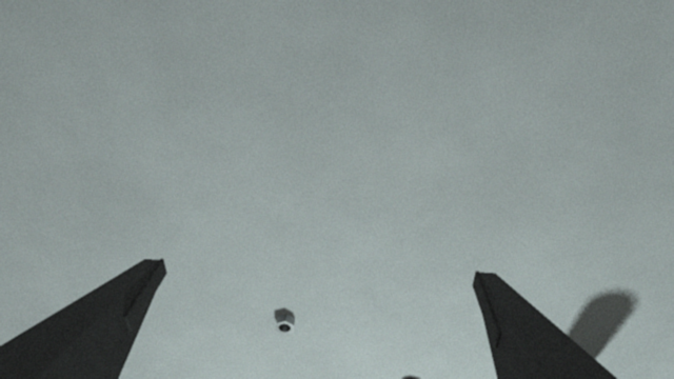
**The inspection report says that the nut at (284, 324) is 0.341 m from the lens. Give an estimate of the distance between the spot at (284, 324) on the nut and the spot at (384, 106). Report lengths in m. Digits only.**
0.203

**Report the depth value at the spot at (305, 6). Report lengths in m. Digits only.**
0.213

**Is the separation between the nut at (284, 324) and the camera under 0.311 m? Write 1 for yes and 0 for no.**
0

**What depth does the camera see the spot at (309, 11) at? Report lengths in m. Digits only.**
0.214

